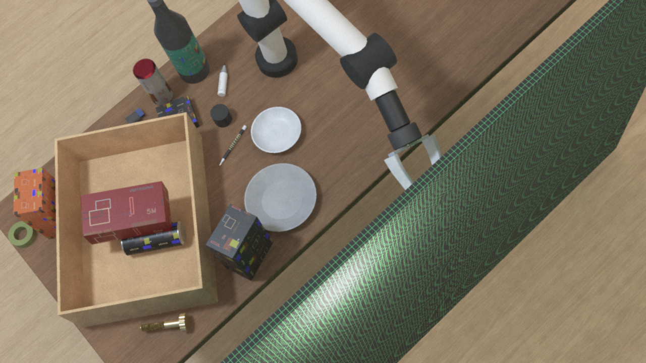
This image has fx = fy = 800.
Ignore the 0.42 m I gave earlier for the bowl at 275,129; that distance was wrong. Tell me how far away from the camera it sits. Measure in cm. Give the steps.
Real size ~ 11.3 cm
Edges: (258, 147), (293, 112)
Apparent size = sqrt((293 - 258)**2 + (147 - 112)**2) = 49 px
Depth = focal length * real size / apparent size = 800 * 11.3 / 49 = 184.5 cm
